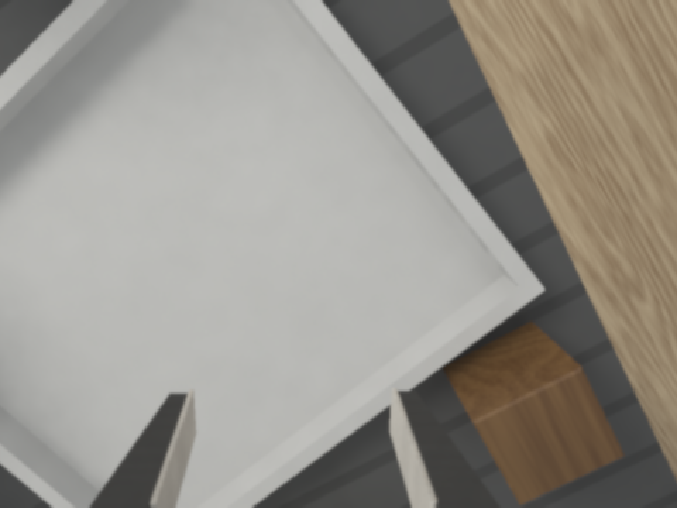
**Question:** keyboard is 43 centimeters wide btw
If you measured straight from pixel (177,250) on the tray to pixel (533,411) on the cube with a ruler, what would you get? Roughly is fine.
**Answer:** 14 centimeters.

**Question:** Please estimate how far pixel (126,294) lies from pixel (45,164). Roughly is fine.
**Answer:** 6 centimeters.

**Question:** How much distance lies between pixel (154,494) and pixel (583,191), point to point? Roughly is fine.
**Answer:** 19 centimeters.

